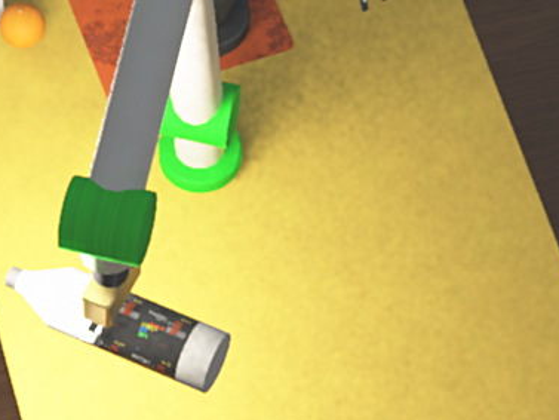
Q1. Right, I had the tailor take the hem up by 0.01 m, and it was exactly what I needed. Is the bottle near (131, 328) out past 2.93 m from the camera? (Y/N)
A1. Y

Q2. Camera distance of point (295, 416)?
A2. About 3.88 m.

